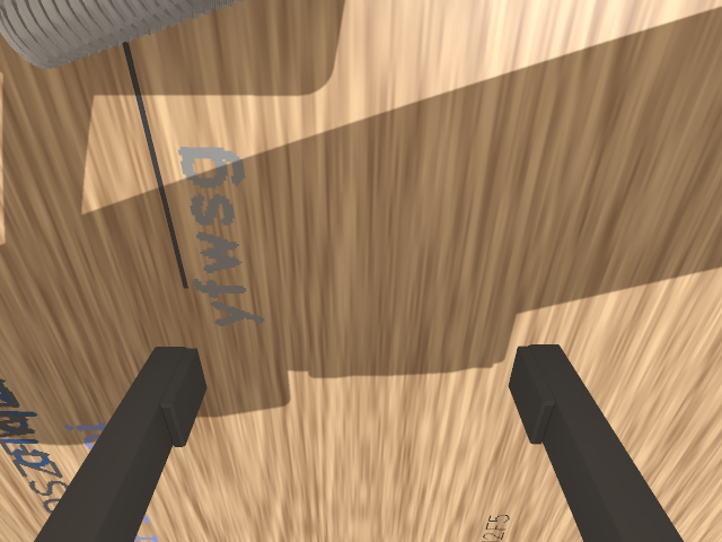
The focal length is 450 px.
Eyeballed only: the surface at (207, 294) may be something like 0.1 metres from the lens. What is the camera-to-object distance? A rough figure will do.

0.11 metres

